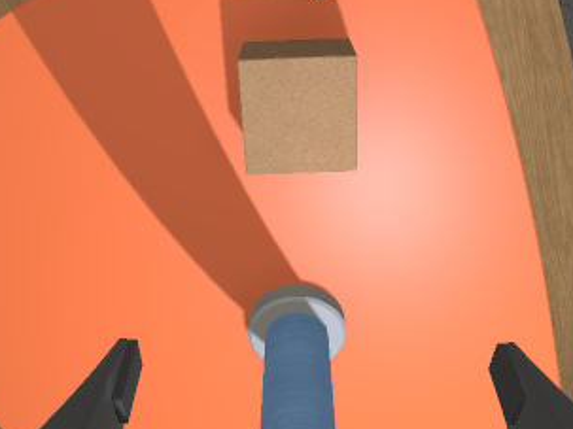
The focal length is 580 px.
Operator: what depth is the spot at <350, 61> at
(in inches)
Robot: Approximately 14.3 inches.
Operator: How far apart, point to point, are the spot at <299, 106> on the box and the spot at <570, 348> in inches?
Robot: Approximately 59 inches.
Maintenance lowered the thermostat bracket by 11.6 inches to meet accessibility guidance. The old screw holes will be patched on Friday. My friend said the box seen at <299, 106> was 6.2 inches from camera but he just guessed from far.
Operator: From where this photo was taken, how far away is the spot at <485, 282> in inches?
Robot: About 20.3 inches.
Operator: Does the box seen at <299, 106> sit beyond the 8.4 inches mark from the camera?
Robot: yes
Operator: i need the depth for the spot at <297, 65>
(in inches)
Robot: It's about 14.3 inches away.
